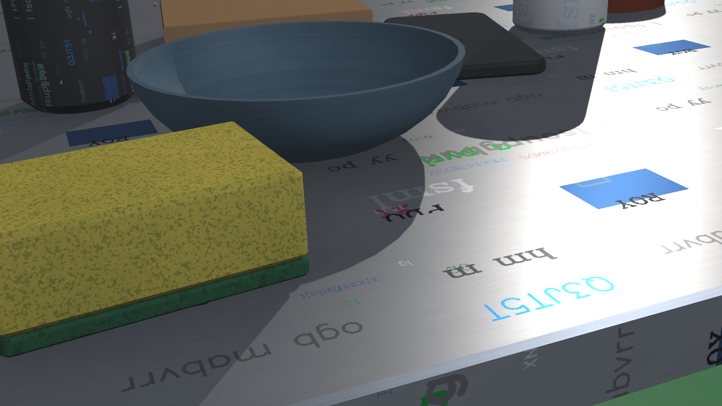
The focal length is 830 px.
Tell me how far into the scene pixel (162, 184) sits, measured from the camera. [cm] 24.9cm
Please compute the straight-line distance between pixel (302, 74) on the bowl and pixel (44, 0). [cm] 13.5cm
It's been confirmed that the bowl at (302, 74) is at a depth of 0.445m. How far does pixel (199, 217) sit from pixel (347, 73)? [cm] 21.4cm
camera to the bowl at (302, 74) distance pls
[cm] 44.5cm
